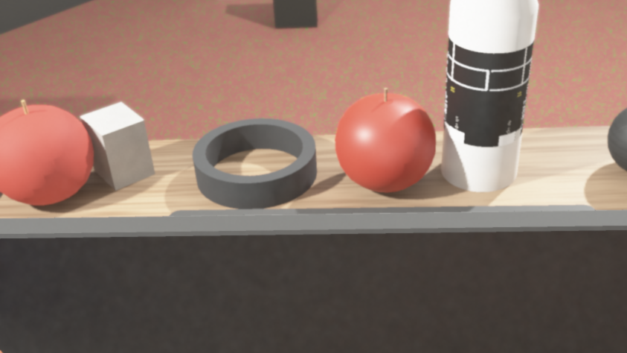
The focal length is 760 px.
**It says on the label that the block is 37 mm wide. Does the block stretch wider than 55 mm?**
No

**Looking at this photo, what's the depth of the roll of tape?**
492 mm

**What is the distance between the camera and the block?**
509 mm

